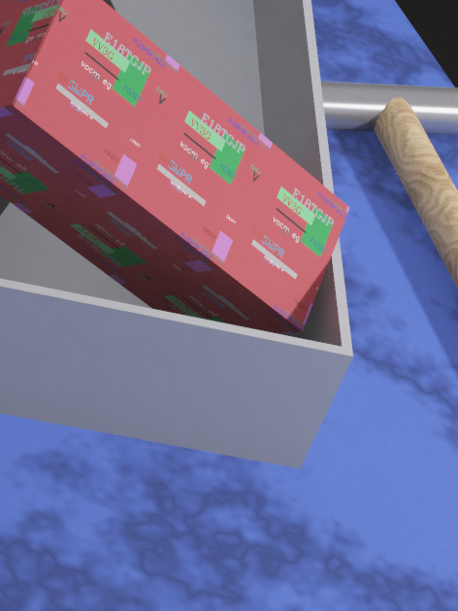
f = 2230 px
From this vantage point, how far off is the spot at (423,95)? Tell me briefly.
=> The spot at (423,95) has a depth from the camera of 1255 mm.
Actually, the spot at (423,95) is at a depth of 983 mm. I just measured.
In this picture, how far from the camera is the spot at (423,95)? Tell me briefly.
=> Measured from the camera, the spot at (423,95) is 983 mm away.
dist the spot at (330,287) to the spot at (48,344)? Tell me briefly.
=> Going straight from the spot at (330,287) to the spot at (48,344) covers 109 mm.
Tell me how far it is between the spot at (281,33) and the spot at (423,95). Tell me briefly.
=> Going straight from the spot at (281,33) to the spot at (423,95) covers 71 mm.
